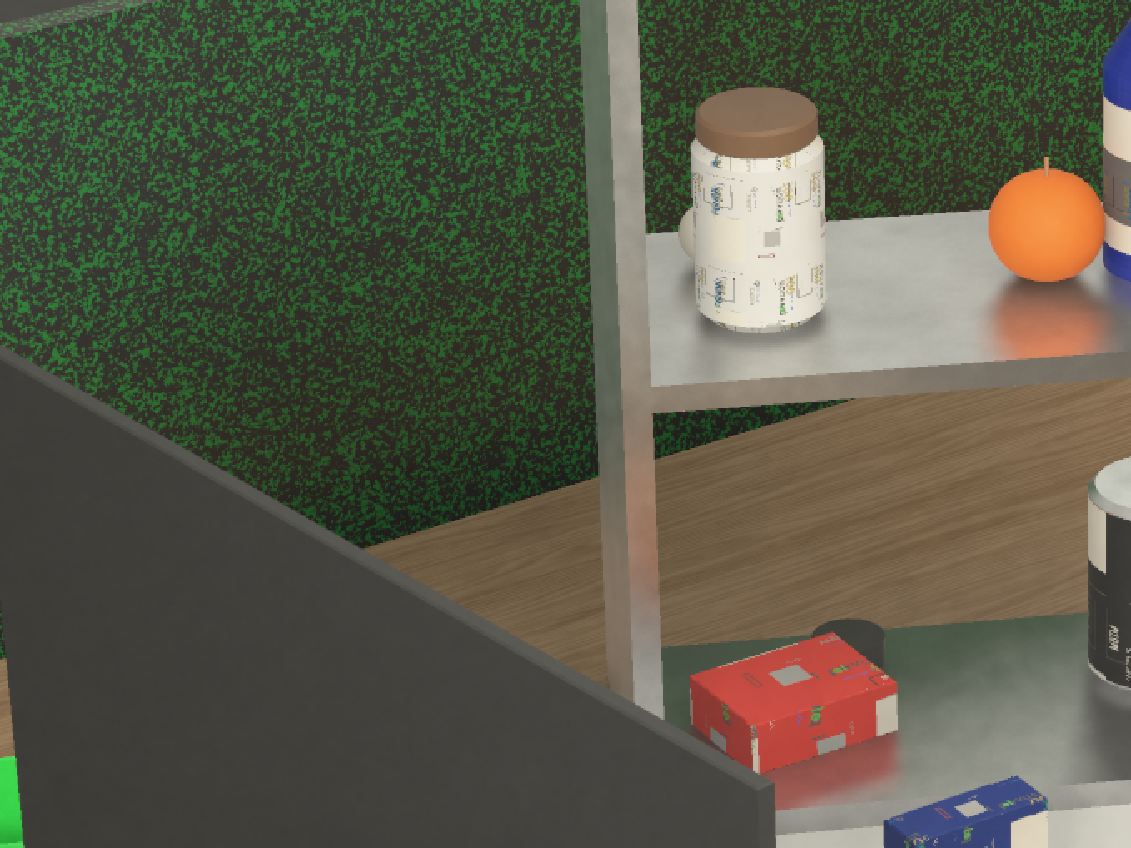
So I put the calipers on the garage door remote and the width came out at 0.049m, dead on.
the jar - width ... 0.06m
